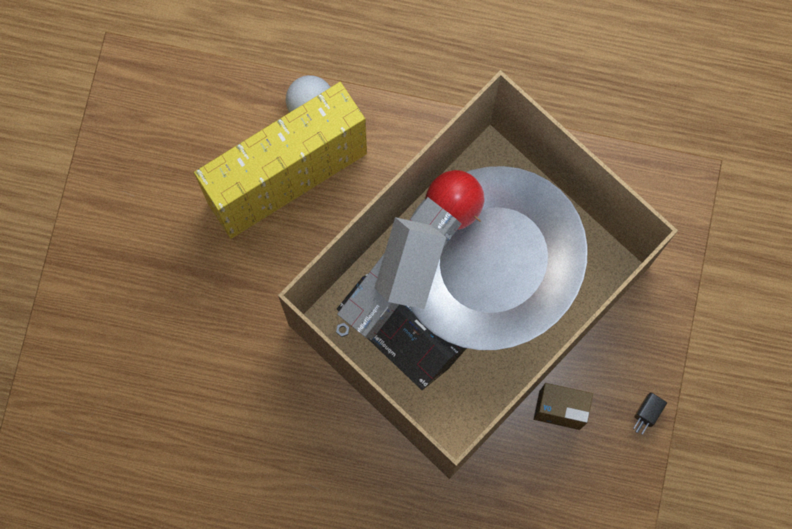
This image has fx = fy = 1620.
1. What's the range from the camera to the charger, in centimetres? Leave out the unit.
214
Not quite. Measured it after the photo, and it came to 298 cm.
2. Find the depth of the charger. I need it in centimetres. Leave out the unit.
298
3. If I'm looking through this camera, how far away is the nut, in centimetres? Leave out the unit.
305
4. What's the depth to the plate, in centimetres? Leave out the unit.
293
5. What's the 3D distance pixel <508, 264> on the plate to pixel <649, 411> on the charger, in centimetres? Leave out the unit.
38
